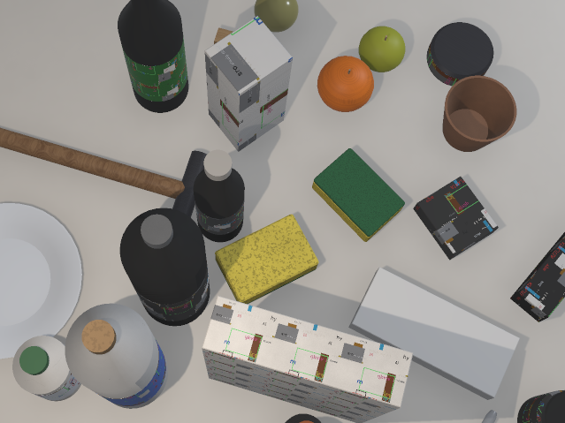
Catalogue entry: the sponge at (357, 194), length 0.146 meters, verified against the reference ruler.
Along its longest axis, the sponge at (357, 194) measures 0.146 meters.
